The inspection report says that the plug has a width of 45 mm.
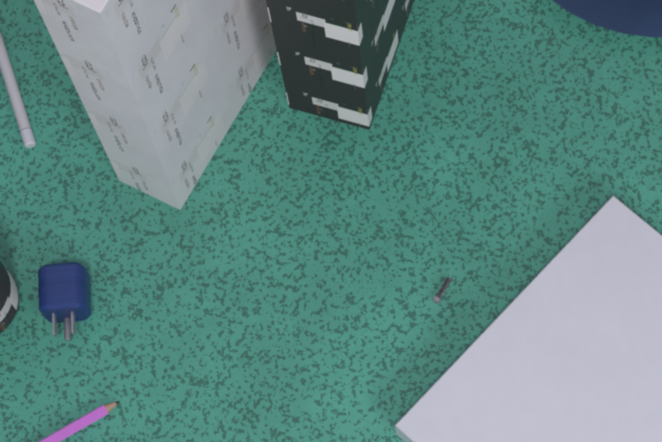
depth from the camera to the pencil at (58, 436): 1545 mm
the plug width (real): 45 mm
